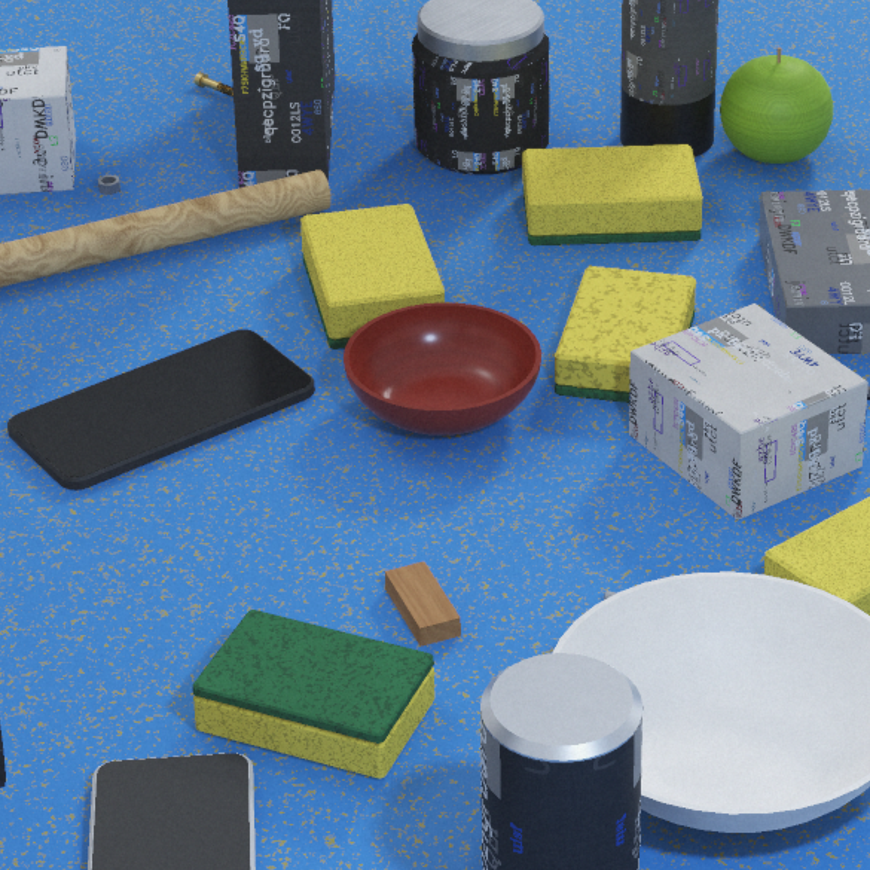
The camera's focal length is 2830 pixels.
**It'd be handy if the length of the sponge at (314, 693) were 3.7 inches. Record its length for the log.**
About 4 inches

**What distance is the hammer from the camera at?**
About 65.6 inches

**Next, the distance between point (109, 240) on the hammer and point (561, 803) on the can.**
About 24.9 inches

